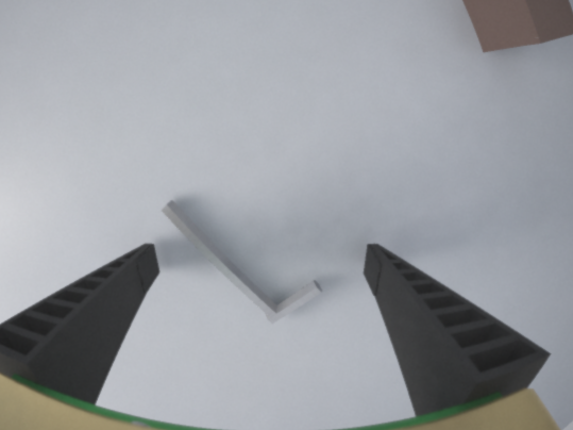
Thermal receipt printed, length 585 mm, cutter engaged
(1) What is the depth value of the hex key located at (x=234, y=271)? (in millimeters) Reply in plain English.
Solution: It's about 132 mm away.
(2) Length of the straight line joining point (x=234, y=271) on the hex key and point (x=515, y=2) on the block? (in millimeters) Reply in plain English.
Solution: They're about 173 mm apart.
